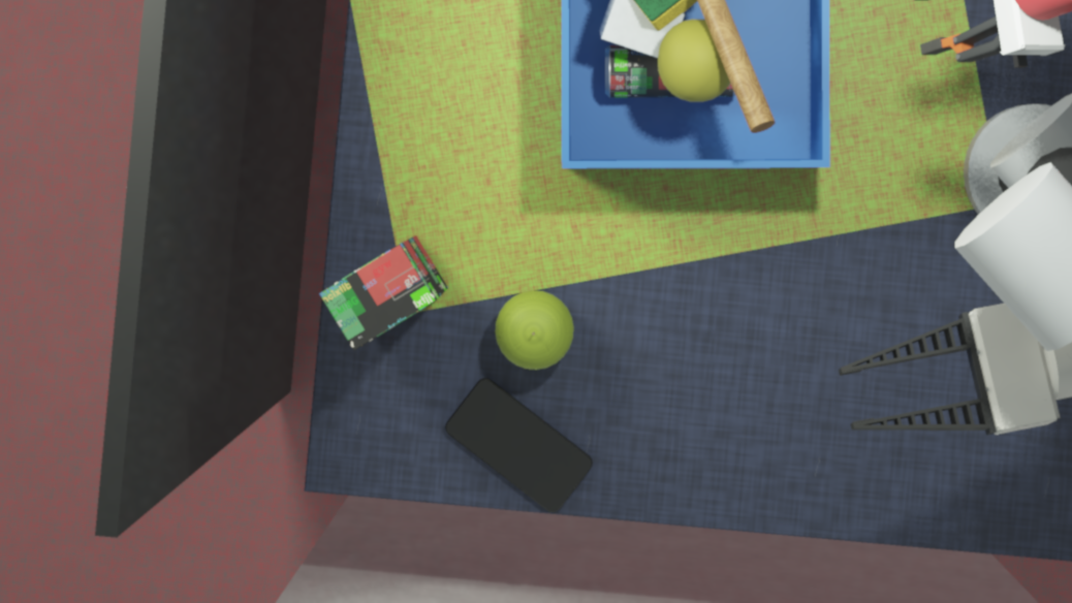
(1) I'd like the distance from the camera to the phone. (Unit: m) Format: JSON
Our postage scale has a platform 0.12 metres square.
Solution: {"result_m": 2.21}
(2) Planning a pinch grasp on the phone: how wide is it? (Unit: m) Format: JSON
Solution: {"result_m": 0.07}
